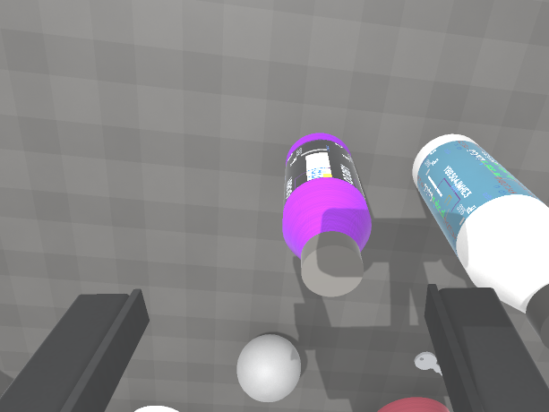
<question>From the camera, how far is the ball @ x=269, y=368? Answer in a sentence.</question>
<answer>The range from the camera to the ball @ x=269, y=368 is 36.1 cm.</answer>
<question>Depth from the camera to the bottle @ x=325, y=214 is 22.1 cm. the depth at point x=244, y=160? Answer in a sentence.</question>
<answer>Measured from the camera, point x=244, y=160 is 33 cm away.</answer>
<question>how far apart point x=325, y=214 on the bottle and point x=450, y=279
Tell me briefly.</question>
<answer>Straight-line distance, point x=325, y=214 on the bottle to point x=450, y=279: 20.7 cm.</answer>
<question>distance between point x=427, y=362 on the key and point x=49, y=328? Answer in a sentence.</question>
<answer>A straight line from point x=427, y=362 on the key to point x=49, y=328 would be 35.6 cm long.</answer>
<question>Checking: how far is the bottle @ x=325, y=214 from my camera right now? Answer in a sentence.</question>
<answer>The distance between the lens and the bottle @ x=325, y=214 is 22.1 cm.</answer>
